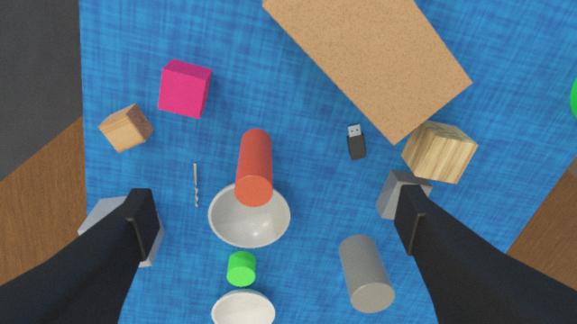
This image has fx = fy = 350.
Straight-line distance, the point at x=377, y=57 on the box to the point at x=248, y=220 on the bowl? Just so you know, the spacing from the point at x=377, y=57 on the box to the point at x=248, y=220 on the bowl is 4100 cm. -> It looks closer to 23 cm, so I'd double-check that 4100 cm.
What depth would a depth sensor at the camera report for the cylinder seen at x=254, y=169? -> approx. 27.8 cm
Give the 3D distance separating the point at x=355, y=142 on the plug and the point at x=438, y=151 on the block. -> approx. 7.8 cm
